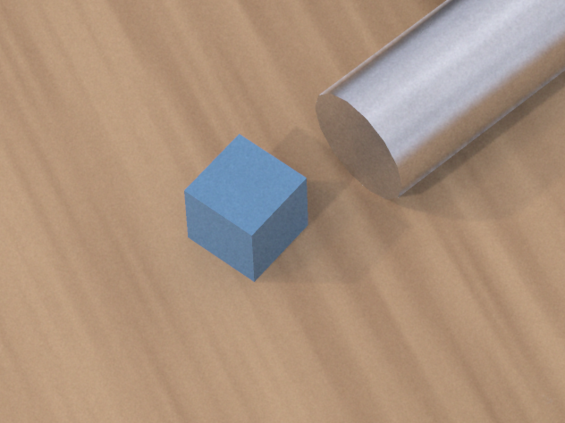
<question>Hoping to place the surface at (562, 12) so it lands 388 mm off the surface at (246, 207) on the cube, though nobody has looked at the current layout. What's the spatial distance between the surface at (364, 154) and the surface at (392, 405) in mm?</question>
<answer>about 55mm</answer>
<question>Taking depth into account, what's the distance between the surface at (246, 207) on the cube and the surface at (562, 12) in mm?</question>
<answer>about 80mm</answer>
